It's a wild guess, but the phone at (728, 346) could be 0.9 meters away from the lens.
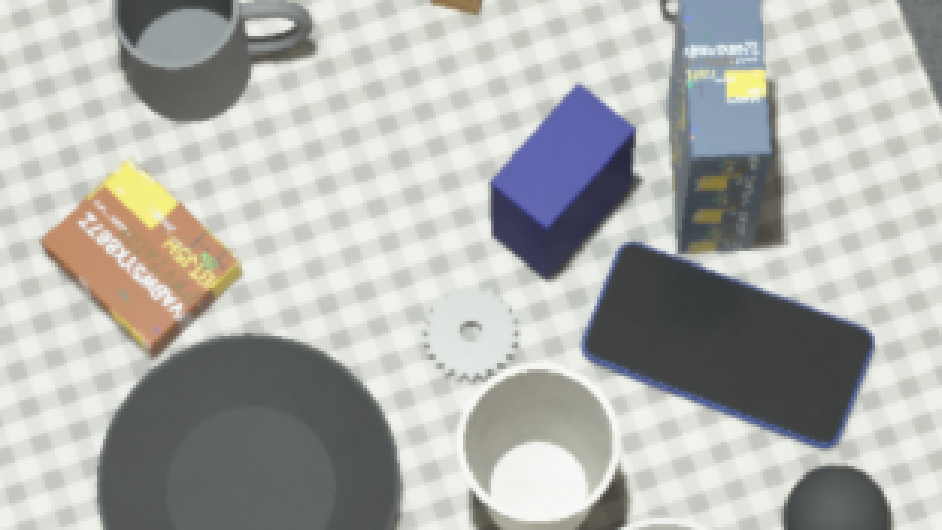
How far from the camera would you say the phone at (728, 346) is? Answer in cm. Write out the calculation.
Physical span ≈ 7.0 cm
Edges: (705, 403), (750, 284)
Span in the image = √((750 − 705)² + (403 − 284)²) = 127 px
Focal length ≈ 3610 px
Depth = focal length × physical span ÷ span in the image = 3610 × 7.0 ÷ 127 = 199.0 cm
